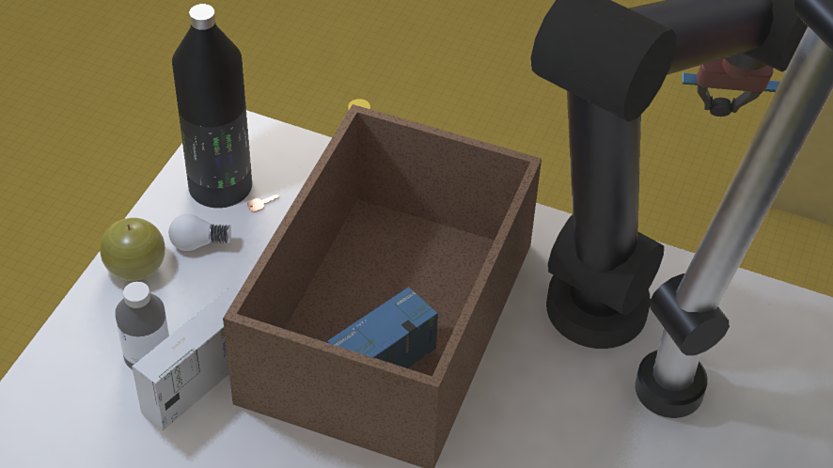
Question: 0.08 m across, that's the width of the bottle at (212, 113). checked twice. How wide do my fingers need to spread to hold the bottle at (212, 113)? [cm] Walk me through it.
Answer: Real span ≈ 8.0 cm (given)
No estimate is needed, so the answer is 8.0 cm.
